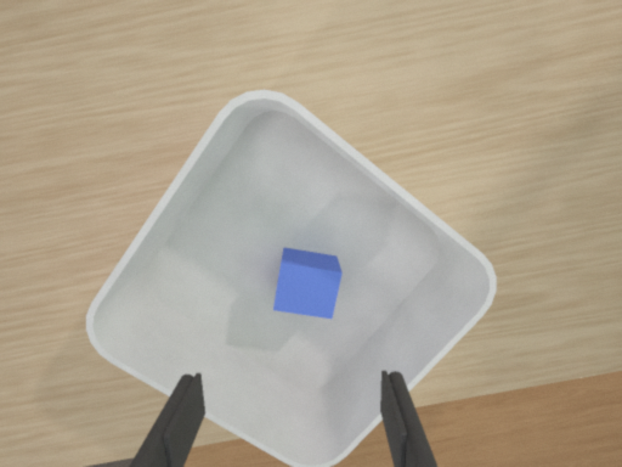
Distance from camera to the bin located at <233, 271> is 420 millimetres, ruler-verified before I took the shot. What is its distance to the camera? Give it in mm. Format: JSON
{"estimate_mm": 420}
